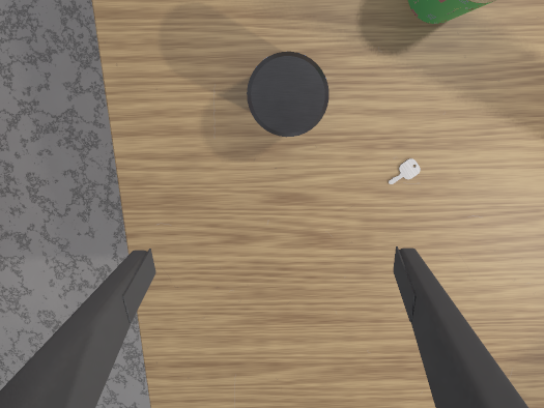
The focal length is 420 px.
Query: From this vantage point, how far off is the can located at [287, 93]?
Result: About 372 millimetres.
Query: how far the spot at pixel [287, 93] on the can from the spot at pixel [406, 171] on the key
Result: About 200 millimetres.
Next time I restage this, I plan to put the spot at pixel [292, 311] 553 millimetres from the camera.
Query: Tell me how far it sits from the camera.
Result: About 552 millimetres.
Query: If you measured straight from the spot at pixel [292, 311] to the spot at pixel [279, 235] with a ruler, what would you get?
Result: About 108 millimetres.
